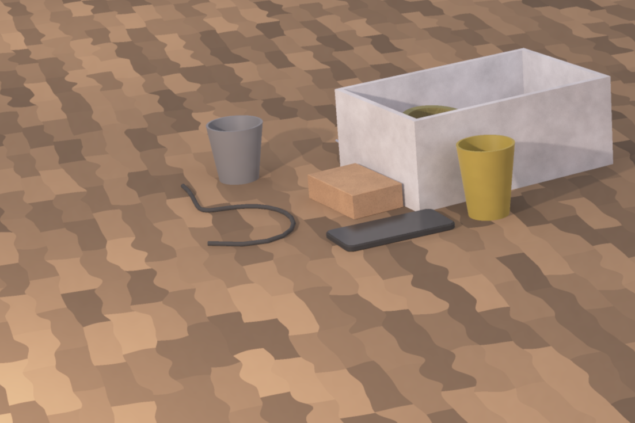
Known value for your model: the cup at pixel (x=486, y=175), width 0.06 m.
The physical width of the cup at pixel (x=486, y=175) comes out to 0.06 m.
